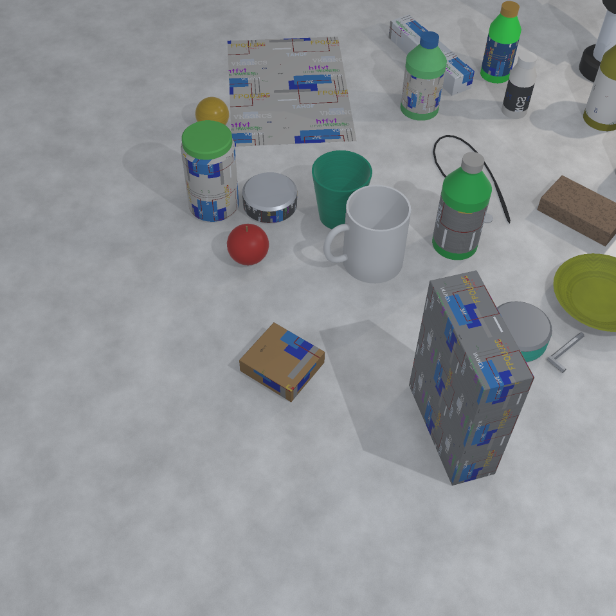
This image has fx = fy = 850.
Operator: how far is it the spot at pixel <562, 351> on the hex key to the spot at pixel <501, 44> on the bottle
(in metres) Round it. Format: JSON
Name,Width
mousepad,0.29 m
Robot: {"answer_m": 0.6}
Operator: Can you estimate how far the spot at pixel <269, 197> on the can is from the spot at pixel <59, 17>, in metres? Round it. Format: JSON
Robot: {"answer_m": 0.67}
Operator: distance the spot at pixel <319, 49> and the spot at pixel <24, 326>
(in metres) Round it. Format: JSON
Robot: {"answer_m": 0.77}
